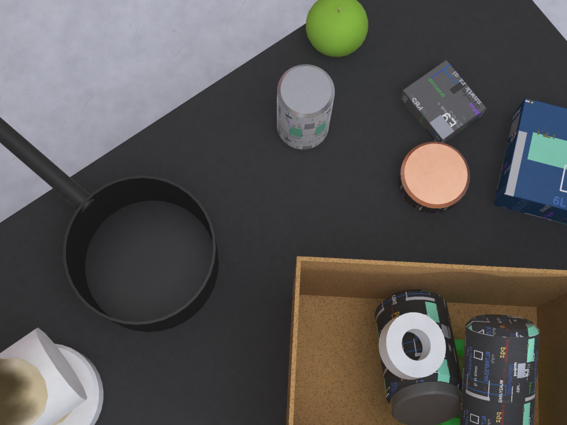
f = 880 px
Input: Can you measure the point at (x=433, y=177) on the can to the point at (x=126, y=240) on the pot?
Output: roughly 38.2 cm
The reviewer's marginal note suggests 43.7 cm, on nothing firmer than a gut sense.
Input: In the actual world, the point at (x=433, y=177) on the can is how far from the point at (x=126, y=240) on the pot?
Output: roughly 38.2 cm
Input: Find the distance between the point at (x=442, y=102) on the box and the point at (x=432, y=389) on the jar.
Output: roughly 38.2 cm
